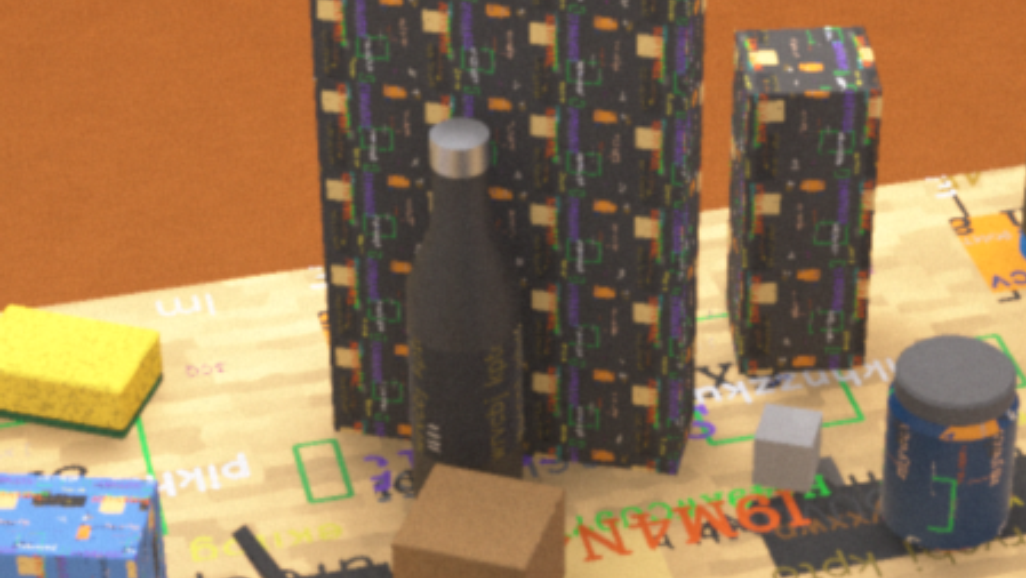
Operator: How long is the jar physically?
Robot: The true length of the jar, not its pixel size, is 0.1 meters.
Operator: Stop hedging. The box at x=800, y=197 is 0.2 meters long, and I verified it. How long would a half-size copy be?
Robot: Going by the figure you gave, it's 0.1 meters.
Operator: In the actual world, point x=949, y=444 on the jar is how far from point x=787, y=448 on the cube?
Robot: As the crow flies, point x=949, y=444 on the jar to point x=787, y=448 on the cube is 0.1 meters.
